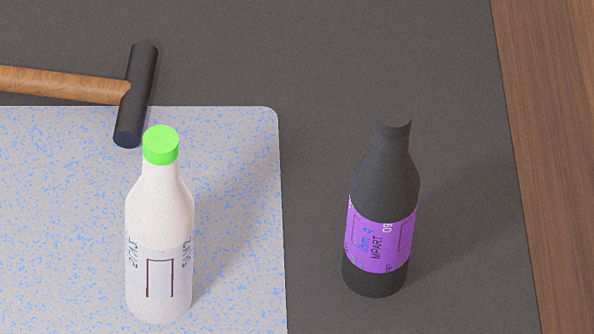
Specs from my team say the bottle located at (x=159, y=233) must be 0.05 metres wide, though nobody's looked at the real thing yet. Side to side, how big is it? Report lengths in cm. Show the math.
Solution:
Distance from the camera ≈ 221.1 cm
Opposite edges: (125, 224), (194, 224)
Size in pixels = 194 − 125 = 69 px
Focal length ≈ 2580 px
Real size = distance from the camera × size in pixels ÷ focal length = 221.1 × 69 ÷ 2580 = 5.9 cm
